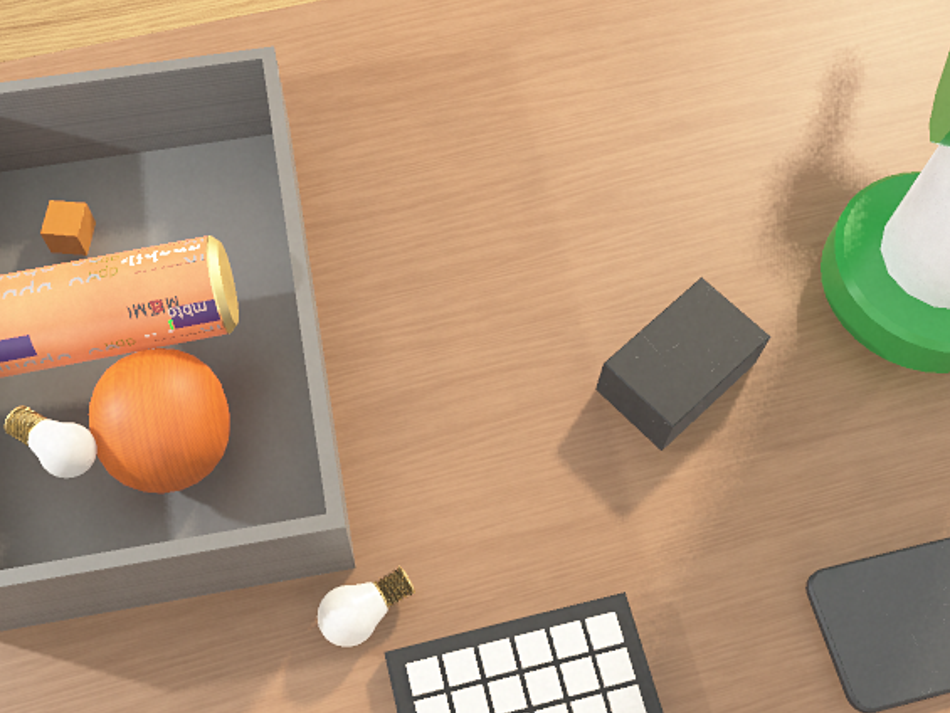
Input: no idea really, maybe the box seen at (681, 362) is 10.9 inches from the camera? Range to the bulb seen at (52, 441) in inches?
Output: Approx. 22 inches
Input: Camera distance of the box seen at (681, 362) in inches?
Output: Approx. 24.6 inches
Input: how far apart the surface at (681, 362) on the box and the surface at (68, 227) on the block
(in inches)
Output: Approx. 14.5 inches
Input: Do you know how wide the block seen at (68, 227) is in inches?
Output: Approx. 1 inch
